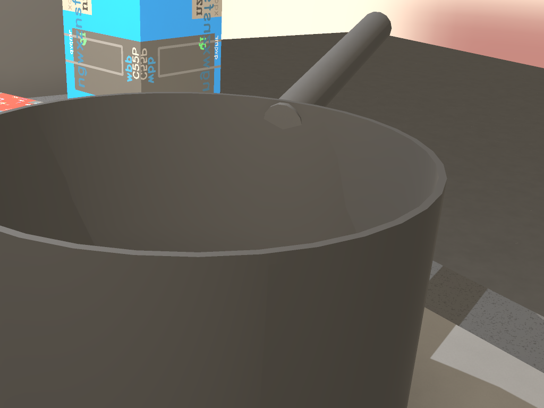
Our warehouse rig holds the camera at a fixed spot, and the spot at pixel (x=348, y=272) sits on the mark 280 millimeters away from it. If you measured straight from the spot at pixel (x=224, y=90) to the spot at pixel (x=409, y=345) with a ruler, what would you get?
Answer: 4857 millimeters
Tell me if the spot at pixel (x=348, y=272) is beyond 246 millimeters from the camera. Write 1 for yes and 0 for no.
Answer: 1
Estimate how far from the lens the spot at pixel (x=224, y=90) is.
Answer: 5104 millimeters
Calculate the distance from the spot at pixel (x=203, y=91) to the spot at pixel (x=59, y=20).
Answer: 563 millimeters
